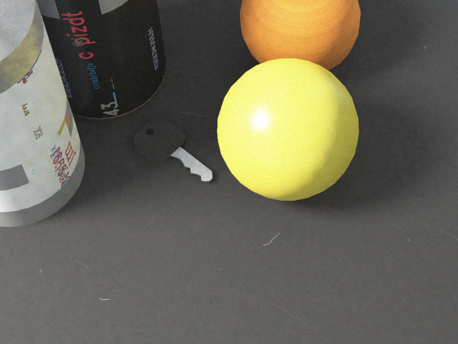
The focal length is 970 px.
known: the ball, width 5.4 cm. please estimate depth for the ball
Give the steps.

True size = 5.4 cm (as stated)
Edge pixels: (217, 129), (358, 129)
Apparent size = 358 - 217 = 141 px
Depth = focal length · true size / apparent size = 970 · 5.4 / 141 = 37.1 cm
